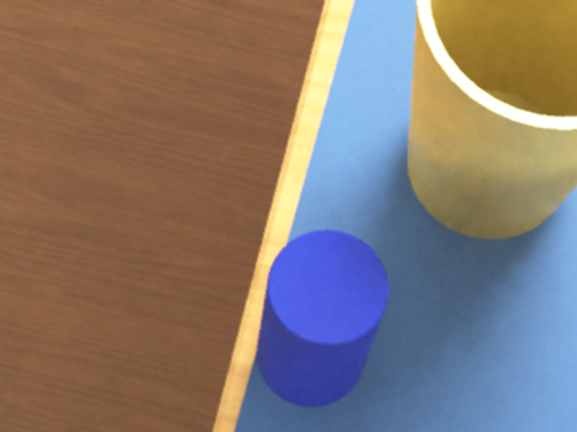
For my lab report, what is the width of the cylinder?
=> Around 33 mm, I'd say.
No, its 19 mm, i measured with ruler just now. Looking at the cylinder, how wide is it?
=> The answer is 19 mm.
